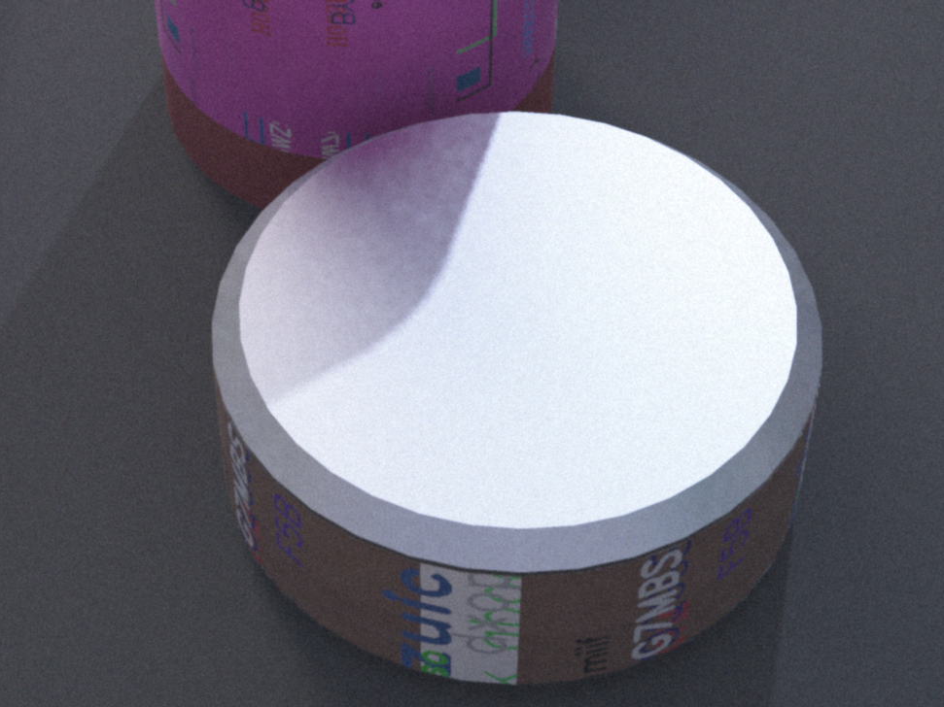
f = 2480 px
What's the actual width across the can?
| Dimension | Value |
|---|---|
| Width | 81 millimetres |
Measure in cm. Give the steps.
Physical span = 8.1 cm (as stated)
No estimate is needed, so the answer is 8.1 cm.
